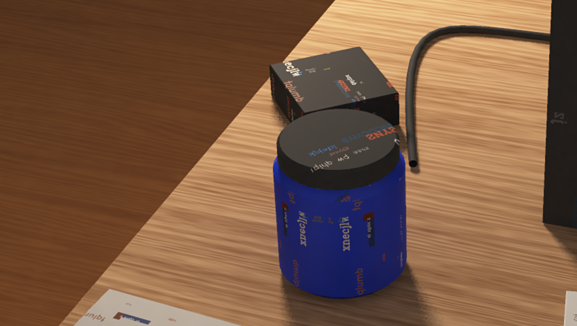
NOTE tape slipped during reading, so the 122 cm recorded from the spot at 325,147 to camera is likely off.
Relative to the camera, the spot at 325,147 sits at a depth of 98 cm.
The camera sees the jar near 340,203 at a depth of 97 cm.
